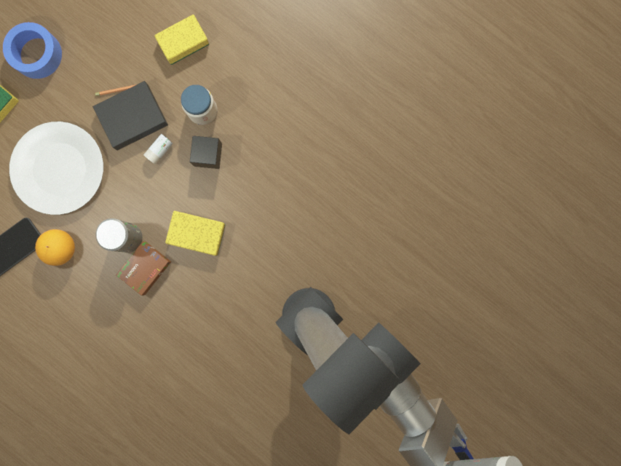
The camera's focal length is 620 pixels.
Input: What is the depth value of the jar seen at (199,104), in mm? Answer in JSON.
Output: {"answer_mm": 1298}
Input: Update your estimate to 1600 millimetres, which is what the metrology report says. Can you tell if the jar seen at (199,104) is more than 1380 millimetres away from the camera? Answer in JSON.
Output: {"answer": true}
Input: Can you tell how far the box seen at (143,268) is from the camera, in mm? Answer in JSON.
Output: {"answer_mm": 1650}
